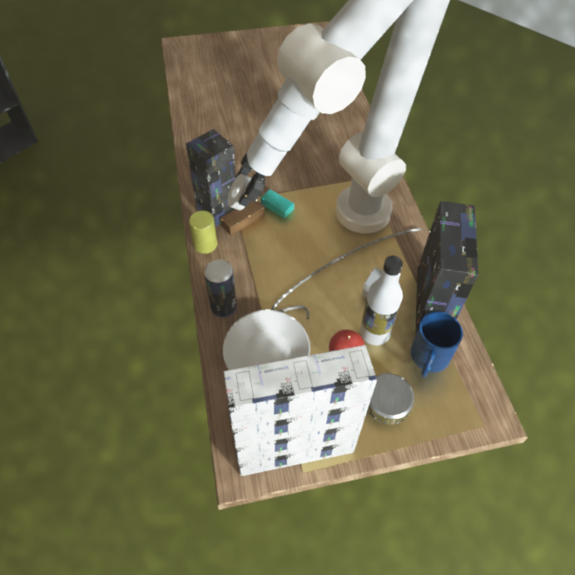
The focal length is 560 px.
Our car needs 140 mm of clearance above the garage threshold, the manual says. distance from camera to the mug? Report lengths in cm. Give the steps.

Actual span ≈ 11.3 cm
Edges: (421, 369), (449, 315)
Span in pixels = √((449 − 421)² + (369 − 315)²) = 61 px
Distance from the camera = focal length × actual span ÷ span in pixels = 560 × 11.3 ÷ 61 = 103.7 cm
